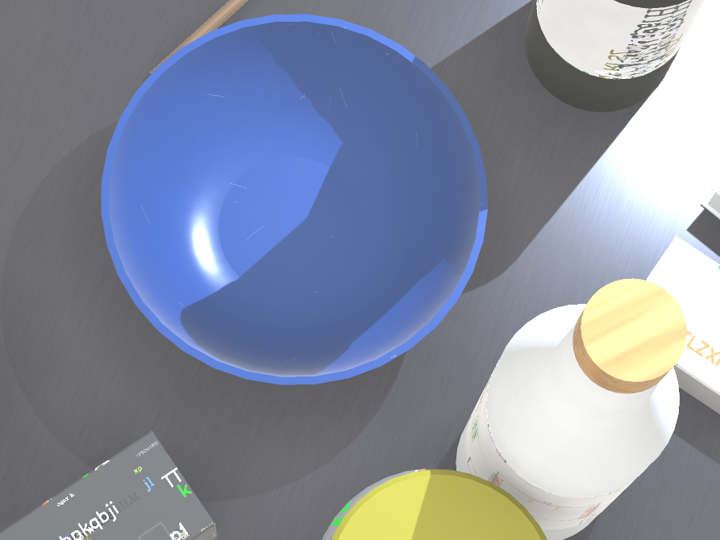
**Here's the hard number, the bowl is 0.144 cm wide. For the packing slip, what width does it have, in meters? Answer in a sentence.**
About 0.144 m, going by the photo. Is 0.144 cm a typo?

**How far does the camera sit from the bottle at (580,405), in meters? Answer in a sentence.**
Its depth is about 0.675 m.

